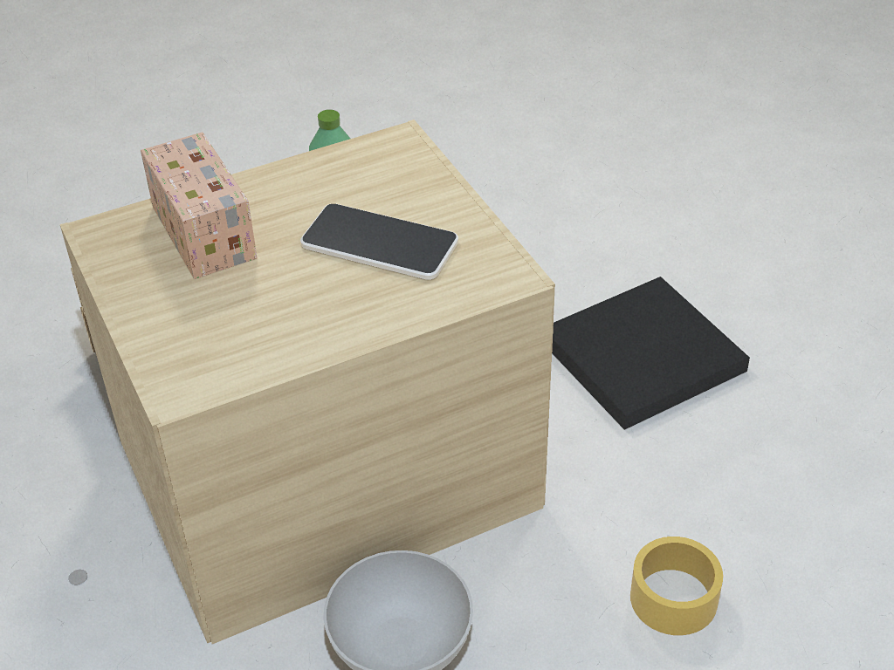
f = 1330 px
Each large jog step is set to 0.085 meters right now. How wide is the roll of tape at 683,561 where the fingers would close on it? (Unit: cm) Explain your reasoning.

Depth ≈ 137.8 cm
Edge pixels: (632, 580), (721, 591)
Size in the image = sqrt((721 - 632)^2 + (591 - 580)^2) = 90 px
Real size = depth * size in the image / focal length = 137.8 * 90 / 1330 = 9.3 cm
